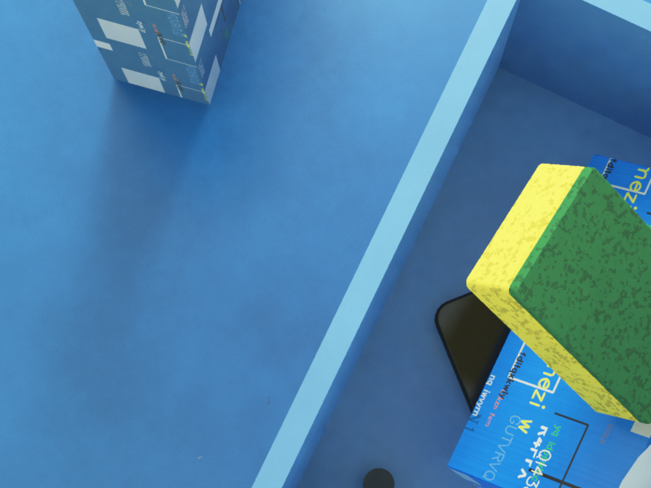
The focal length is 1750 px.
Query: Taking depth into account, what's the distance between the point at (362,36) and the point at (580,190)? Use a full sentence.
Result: The straight-line distance between the point at (362,36) and the point at (580,190) is 26cm.
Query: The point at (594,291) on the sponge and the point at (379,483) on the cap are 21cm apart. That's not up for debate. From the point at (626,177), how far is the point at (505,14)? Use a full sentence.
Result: Measured in 3D, the distance from the point at (626,177) to the point at (505,14) is 13cm.
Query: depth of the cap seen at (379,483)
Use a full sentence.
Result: The range from the camera to the cap seen at (379,483) is 93cm.
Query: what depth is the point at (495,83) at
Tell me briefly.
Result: The point at (495,83) sits 98cm from the camera.
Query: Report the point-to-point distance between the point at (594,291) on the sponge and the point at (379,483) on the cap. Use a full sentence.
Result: The segment joining the point at (594,291) on the sponge and the point at (379,483) on the cap has a length of 21cm.
